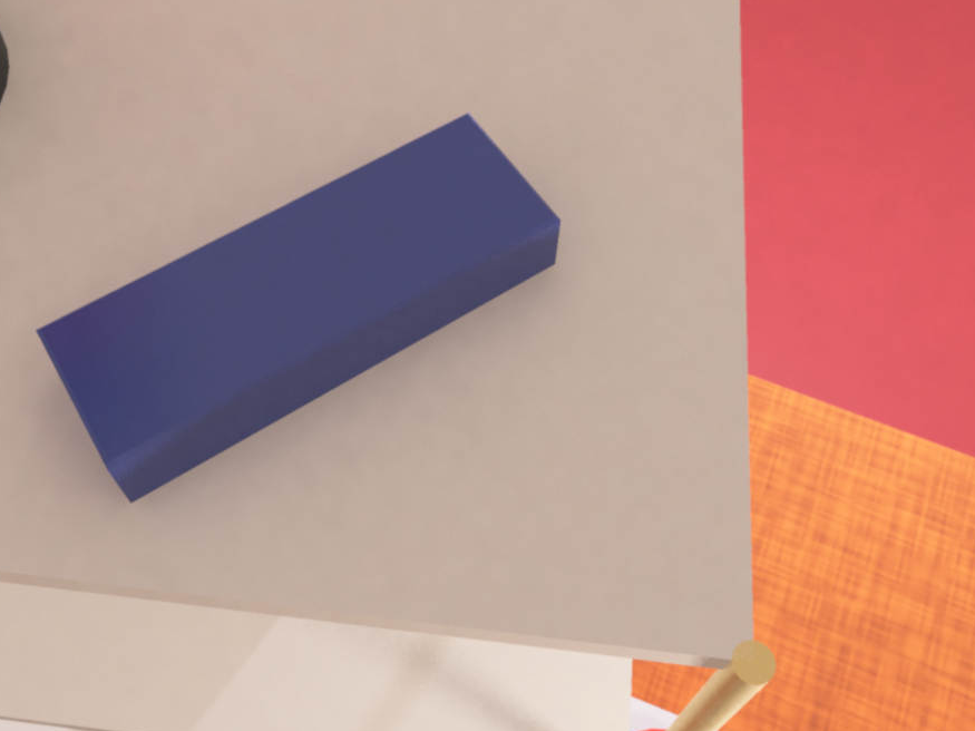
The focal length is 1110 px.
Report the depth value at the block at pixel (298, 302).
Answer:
Around 9 inches
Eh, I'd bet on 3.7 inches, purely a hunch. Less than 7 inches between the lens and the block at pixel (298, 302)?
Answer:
Nope
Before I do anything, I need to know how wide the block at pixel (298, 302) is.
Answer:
Around 1.6 inches
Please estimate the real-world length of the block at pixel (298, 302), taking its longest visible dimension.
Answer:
Around 4.1 inches
